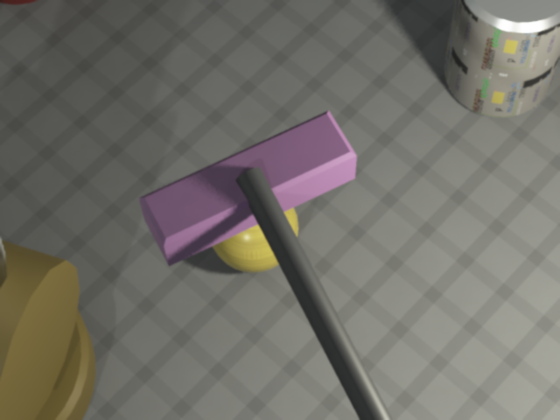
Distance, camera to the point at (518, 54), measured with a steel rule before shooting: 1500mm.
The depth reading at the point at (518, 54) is 1500mm.
